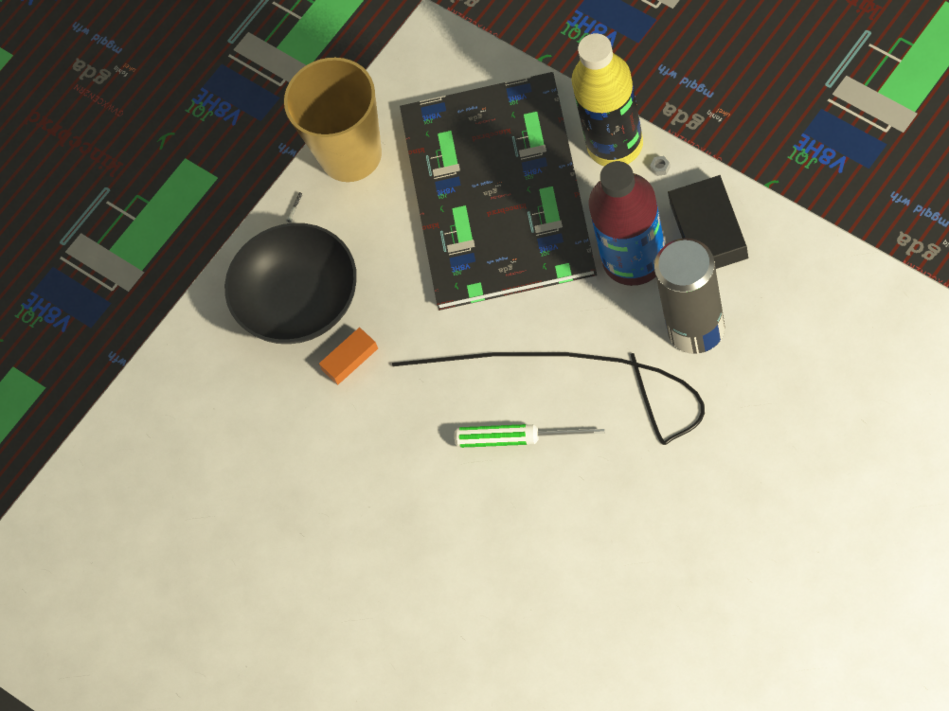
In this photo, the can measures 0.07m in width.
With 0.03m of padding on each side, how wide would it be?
0.13m
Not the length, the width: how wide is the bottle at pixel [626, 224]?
0.08m
